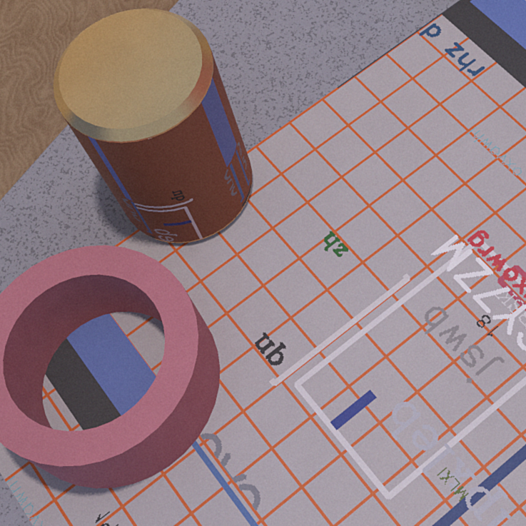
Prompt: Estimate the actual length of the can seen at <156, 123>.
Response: 12.4 cm.

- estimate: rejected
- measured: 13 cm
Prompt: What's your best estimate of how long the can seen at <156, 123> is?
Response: 13 cm.

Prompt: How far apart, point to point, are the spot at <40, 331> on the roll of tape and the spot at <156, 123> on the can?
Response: 13.7 cm.

